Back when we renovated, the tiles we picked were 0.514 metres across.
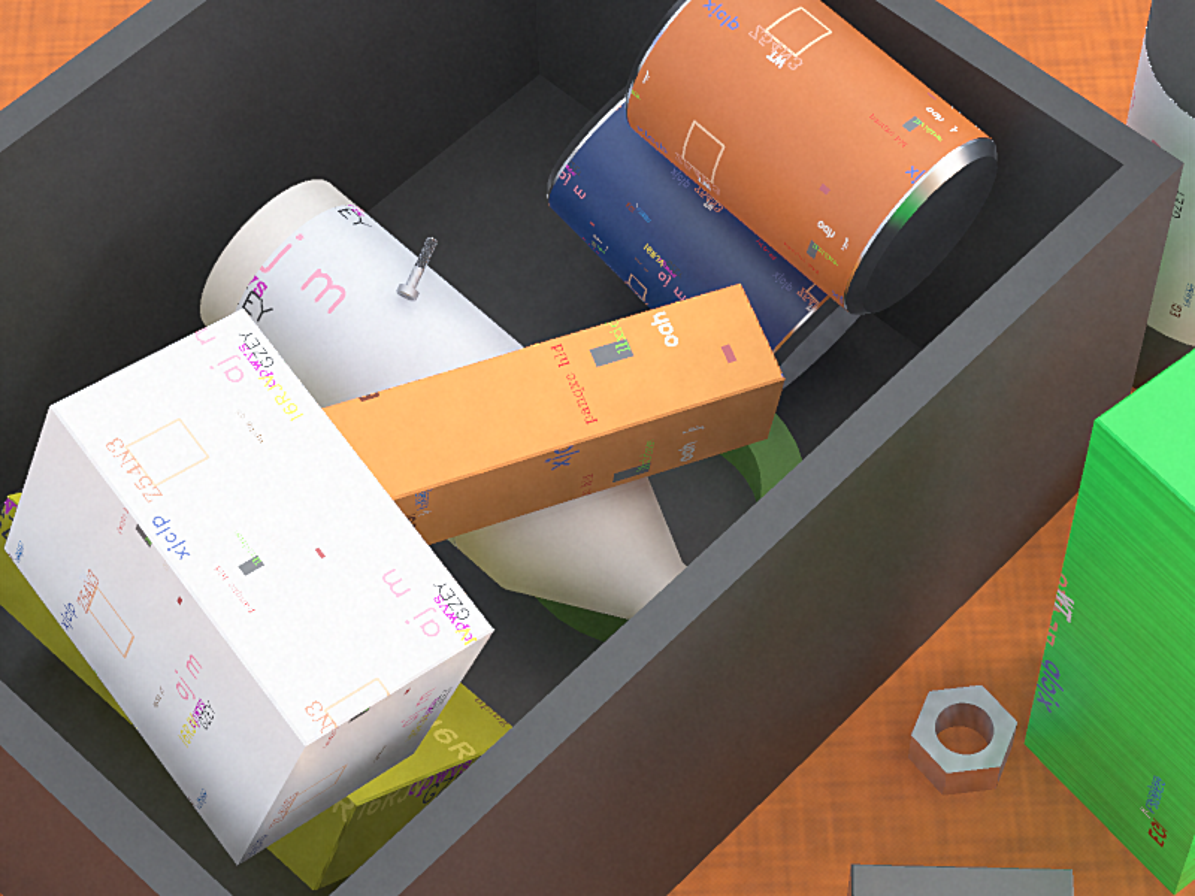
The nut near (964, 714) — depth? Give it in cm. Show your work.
Real span ≈ 3.2 cm
Edge pixels: (918, 722), (1006, 758)
Apparent span = sqrt((1006 - 918)^2 + (758 - 722)^2) = 95 px
Focal length ≈ 2910 px
Distance from the camera = focal length * real span / apparent span = 2910 * 3.2 / 95 = 98.0 cm
